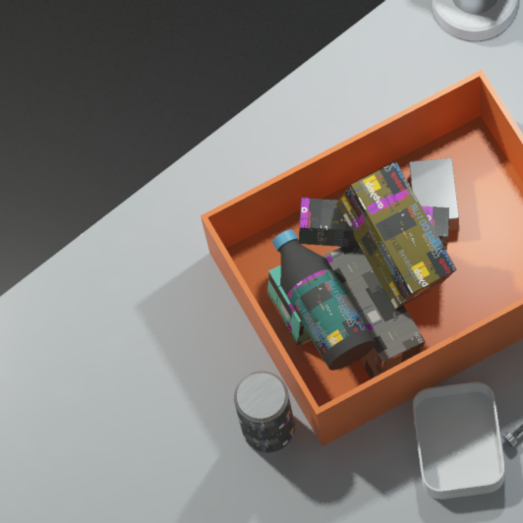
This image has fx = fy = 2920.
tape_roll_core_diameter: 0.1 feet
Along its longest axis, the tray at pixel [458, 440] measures 0.5 feet.
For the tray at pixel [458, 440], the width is 0.3 feet.
